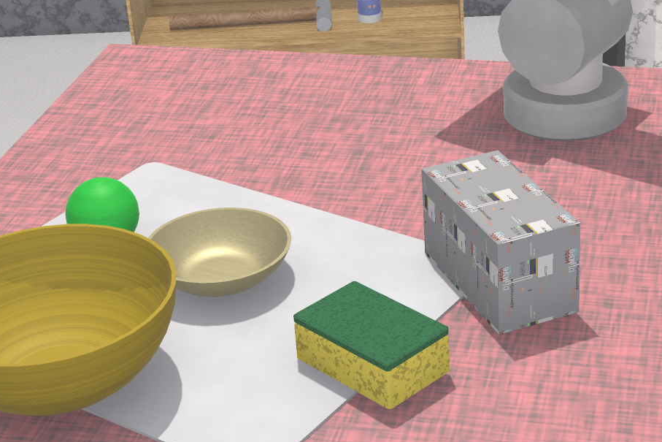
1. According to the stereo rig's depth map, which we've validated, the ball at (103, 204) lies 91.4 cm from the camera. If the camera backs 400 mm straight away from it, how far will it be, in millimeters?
1314 mm
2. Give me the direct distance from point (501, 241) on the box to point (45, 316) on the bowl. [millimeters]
about 258 mm
